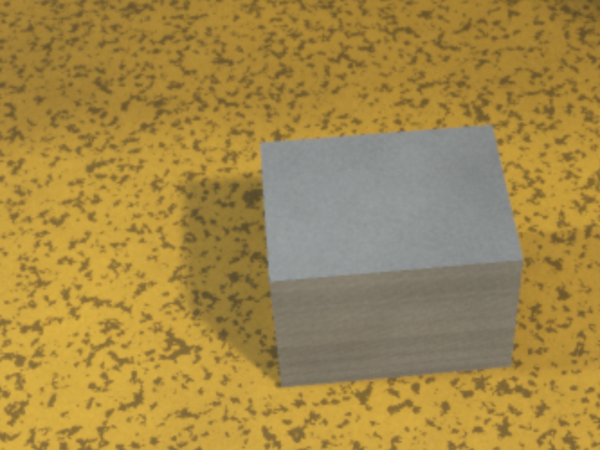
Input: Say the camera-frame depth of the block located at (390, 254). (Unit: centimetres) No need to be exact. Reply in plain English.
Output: Roughly 23 centimetres.
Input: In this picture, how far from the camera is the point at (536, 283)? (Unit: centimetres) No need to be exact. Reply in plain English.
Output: Maybe 27 centimetres.
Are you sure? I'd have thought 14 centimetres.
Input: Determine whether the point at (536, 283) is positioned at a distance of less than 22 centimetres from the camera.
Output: No
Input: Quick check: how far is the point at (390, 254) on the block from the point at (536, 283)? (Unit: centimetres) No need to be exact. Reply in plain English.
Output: Roughly 5 centimetres.
